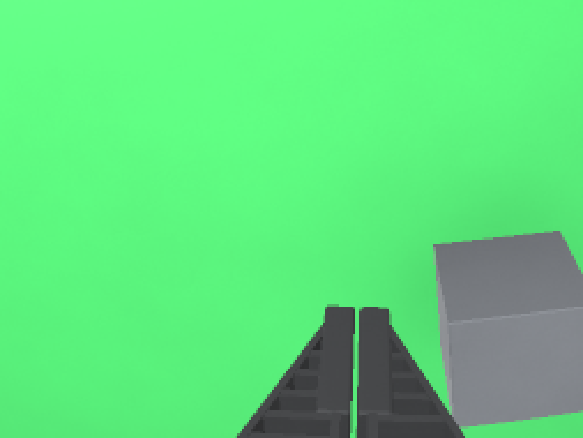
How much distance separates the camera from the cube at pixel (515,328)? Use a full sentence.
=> The camera sees the cube at pixel (515,328) at a depth of 13.6 cm.
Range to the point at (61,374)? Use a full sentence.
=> Relative to the camera, the point at (61,374) sits at a depth of 19.9 cm.
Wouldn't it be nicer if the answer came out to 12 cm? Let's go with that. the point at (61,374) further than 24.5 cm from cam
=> Nope.
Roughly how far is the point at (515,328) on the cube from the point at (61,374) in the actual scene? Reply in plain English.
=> Straight-line distance, the point at (515,328) on the cube to the point at (61,374): 13.8 cm.
